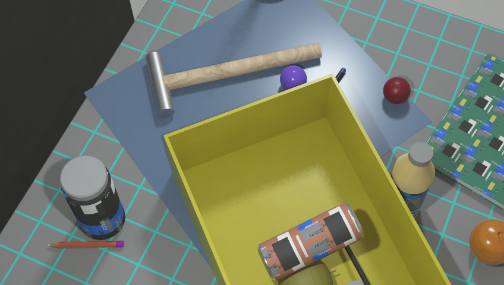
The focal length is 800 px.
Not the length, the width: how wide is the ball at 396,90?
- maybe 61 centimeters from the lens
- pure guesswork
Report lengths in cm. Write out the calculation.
Distance: about 123.9 cm
Endpoints: (383, 90), (410, 90)
Size in pixels = 410 - 383 = 27 px
Physical size = distance * size in pixels / focal length = 123.9 * 27 / 800 = 4.2 cm
